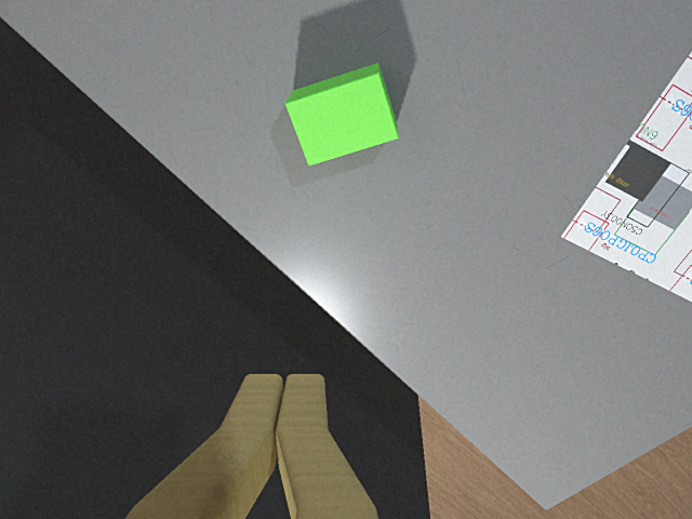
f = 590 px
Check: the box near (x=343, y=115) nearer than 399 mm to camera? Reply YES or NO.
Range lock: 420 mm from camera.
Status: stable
NO
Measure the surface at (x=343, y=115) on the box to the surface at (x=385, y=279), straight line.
168 mm
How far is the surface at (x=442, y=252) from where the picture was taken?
516 mm
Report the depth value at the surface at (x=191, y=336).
663 mm
